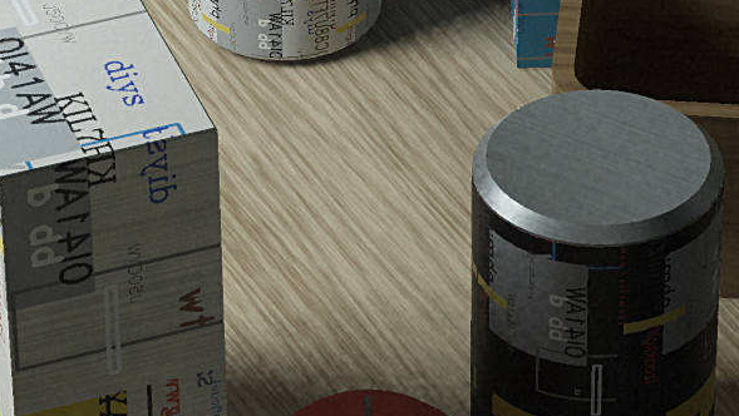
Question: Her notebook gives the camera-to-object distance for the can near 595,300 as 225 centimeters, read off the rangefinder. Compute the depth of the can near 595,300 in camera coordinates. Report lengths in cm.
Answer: 225 centimeters

